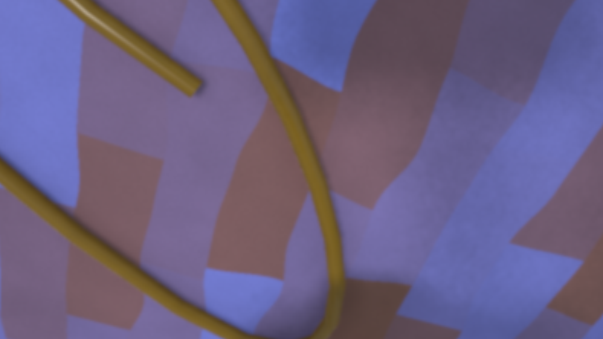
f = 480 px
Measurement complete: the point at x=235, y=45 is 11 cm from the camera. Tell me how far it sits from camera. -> Depth: 11 cm.
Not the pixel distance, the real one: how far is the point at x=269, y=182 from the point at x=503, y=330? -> I get 9.1 cm.
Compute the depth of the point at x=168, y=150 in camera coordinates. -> Depth: 12.7 cm.
